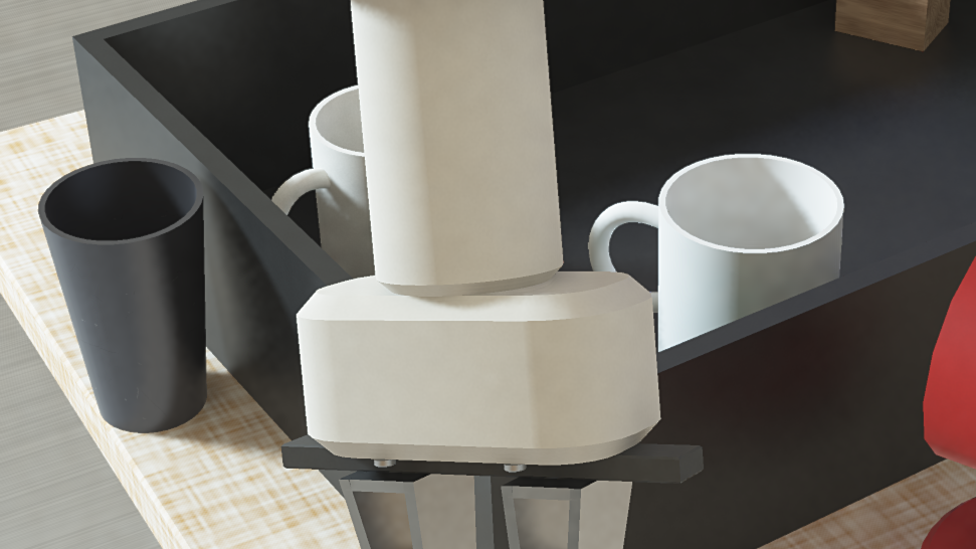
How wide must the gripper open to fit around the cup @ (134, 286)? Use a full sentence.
The true width of the cup @ (134, 286) is 6.3 cm.
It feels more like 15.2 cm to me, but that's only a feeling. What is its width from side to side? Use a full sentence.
Width-wise, the cup @ (134, 286) comes in at 6.3 cm.
